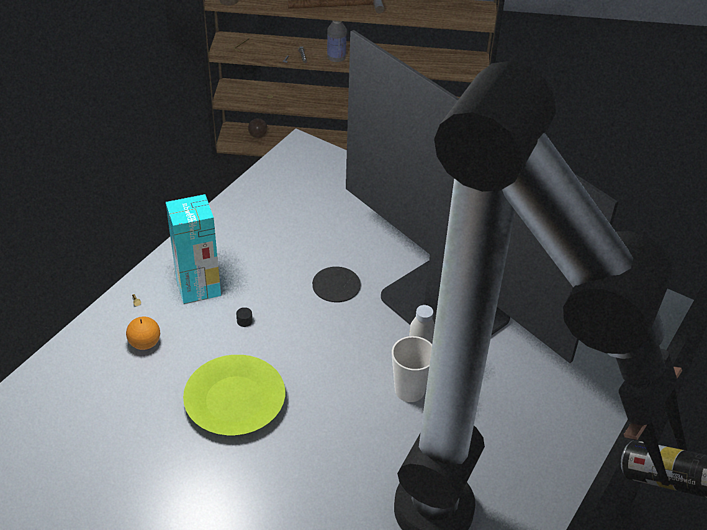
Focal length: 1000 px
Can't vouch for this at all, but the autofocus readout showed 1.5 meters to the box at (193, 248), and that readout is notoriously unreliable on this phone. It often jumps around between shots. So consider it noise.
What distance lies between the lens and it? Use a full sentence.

The box at (193, 248) has a depth from the camera of 1.86 meters.

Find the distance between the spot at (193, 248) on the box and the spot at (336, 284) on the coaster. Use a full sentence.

Measured in 3D, the distance from the spot at (193, 248) on the box to the spot at (336, 284) on the coaster is 0.3 meters.

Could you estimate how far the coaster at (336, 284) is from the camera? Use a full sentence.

The camera is separated from the coaster at (336, 284) by 2 meters.

